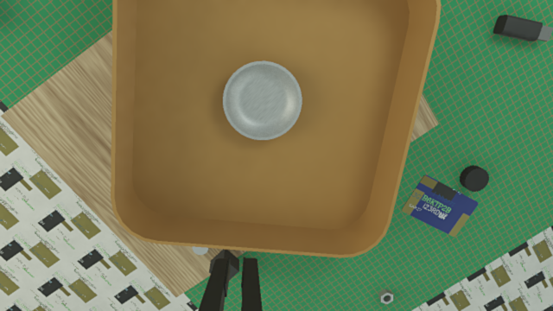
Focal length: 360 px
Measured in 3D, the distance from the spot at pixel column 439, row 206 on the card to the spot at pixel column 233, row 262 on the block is 26.4 centimeters.
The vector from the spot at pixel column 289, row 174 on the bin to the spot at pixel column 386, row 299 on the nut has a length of 22.4 centimeters.
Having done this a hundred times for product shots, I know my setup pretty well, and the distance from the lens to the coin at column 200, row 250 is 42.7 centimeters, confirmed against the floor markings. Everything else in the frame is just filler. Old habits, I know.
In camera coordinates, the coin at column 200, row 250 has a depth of 42.7 centimeters.
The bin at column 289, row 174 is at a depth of 40.8 centimeters.
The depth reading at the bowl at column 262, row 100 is 37.8 centimeters.
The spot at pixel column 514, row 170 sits 43.4 centimeters from the camera.
